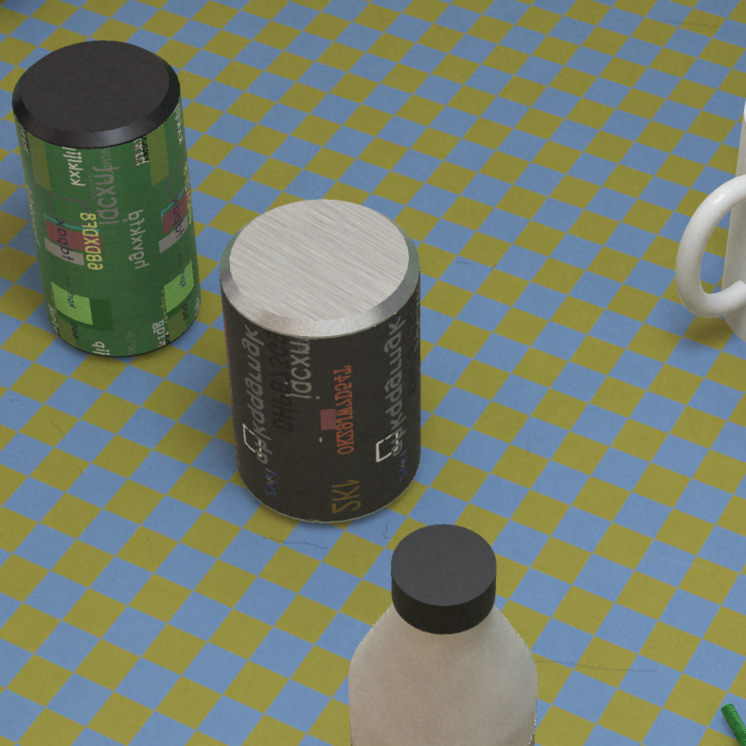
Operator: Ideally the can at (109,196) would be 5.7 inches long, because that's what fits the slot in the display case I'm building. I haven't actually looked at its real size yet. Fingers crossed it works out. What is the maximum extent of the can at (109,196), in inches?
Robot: About 5.2 inches.
